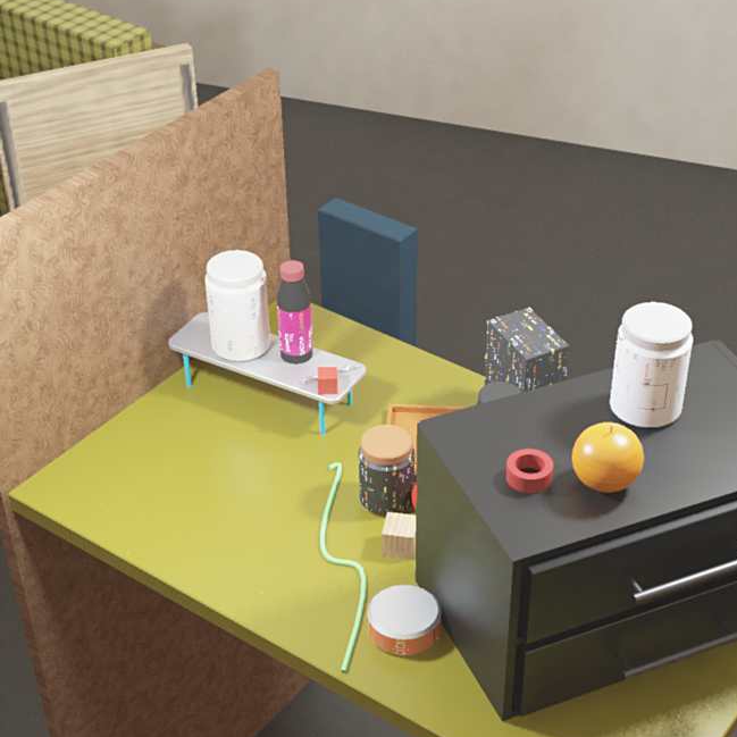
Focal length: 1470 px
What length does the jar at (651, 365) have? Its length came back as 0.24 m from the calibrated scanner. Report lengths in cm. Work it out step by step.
True size: about 24.0 cm (as stated)
Answer: 24.0 cm
